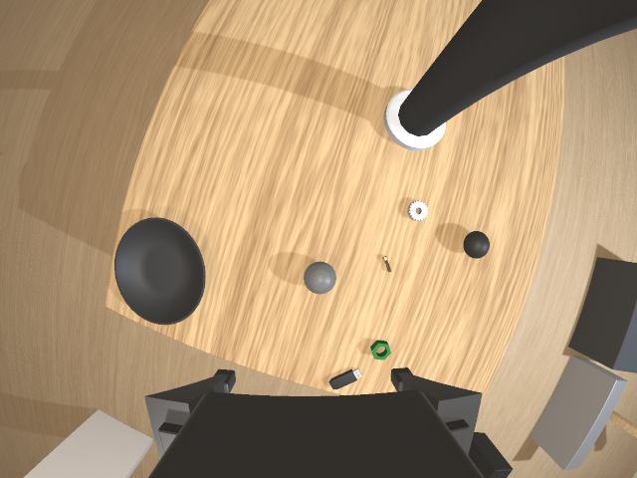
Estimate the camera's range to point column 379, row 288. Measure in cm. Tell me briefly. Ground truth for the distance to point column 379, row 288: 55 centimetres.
Based on your figure, 55 centimetres.
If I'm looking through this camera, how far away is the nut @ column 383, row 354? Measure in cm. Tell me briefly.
It's 55 centimetres away.
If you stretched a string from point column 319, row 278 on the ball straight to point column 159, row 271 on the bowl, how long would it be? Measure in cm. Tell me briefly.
It comes to 31 centimetres.
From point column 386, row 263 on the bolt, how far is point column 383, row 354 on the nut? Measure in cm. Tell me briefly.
It comes to 18 centimetres.
